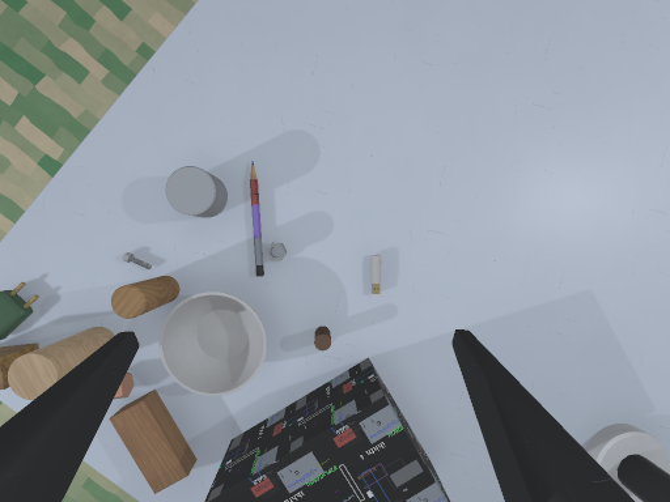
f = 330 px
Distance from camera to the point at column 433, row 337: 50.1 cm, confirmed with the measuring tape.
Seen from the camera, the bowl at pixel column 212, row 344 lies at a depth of 48.1 cm.
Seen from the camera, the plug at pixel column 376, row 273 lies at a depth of 47.9 cm.
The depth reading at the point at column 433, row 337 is 50.1 cm.
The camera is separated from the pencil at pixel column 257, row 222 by 47.1 cm.
